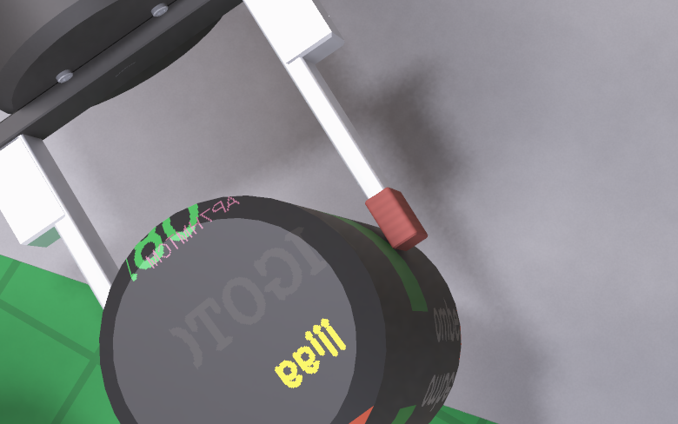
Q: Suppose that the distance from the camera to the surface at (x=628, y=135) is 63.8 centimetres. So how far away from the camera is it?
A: 63.8 centimetres
